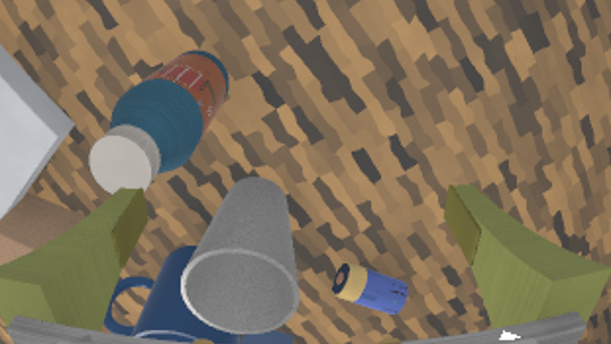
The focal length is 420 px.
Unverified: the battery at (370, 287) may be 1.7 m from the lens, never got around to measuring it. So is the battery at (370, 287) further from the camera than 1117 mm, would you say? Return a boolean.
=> False
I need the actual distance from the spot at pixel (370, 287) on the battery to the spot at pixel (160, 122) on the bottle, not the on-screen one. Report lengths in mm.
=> 242
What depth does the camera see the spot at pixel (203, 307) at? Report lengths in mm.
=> 267
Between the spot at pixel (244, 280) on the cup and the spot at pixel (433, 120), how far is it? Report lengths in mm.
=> 188
